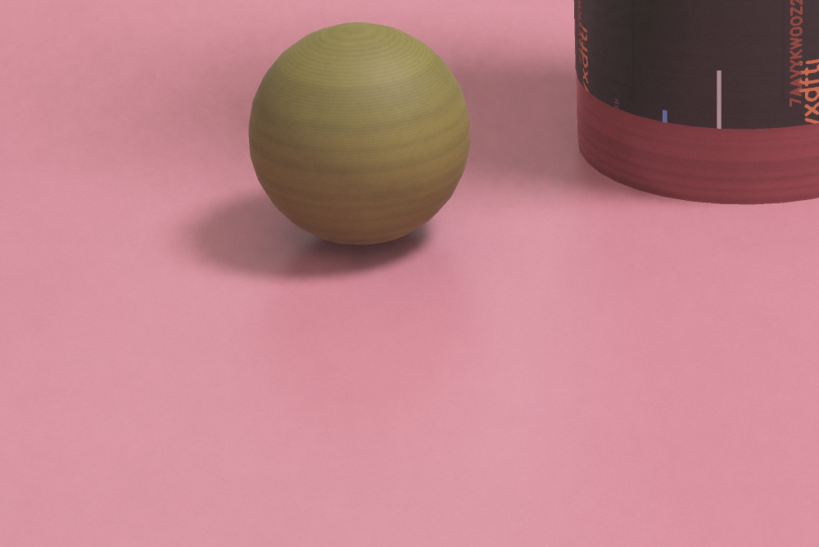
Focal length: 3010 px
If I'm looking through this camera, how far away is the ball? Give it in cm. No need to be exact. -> 52
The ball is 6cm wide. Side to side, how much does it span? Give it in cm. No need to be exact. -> 6
